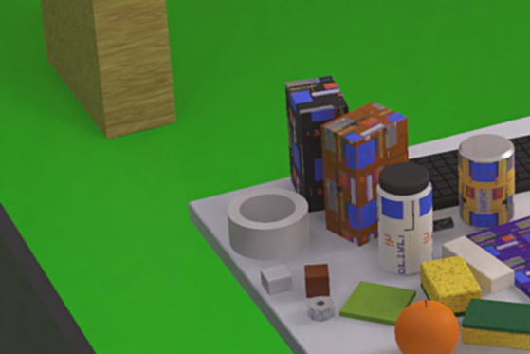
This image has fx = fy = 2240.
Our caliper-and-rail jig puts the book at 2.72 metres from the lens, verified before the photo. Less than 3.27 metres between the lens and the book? yep
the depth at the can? 2.75 metres
